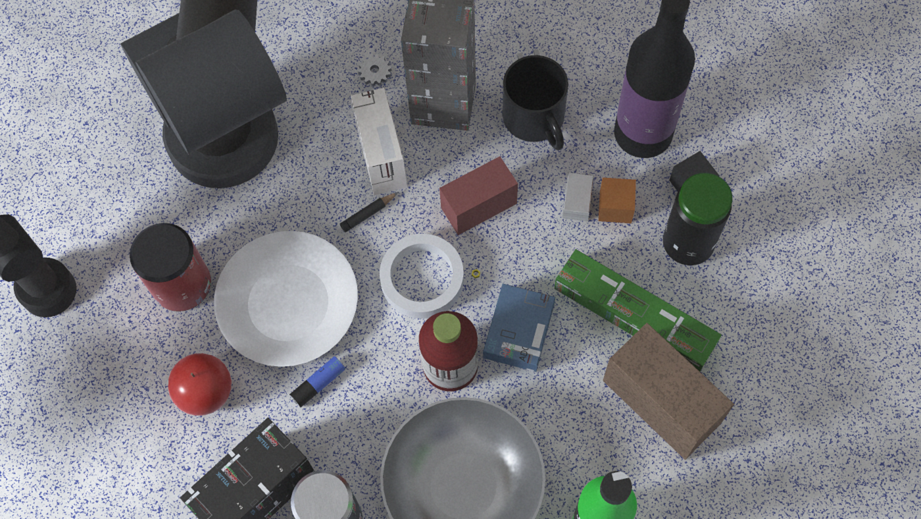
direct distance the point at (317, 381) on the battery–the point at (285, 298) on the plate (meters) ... 0.12
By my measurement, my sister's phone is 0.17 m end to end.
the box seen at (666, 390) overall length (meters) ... 0.14
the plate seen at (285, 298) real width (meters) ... 0.17
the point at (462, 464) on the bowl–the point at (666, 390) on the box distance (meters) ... 0.25
